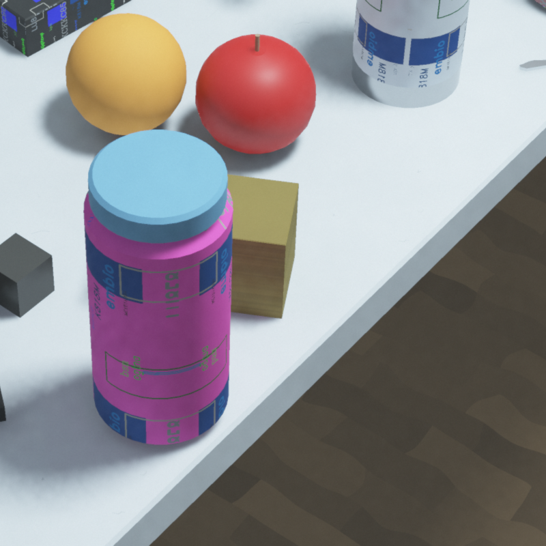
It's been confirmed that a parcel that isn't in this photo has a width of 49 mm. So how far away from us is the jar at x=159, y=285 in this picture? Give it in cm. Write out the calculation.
Actual size ≈ 6.4 cm
Edges: (87, 286), (231, 286)
Apparent size = 231 − 87 = 144 px
Focal length ≈ 1890 px
Depth = focal length × actual size / apparent size = 1890 × 6.4 / 144 = 84.0 cm
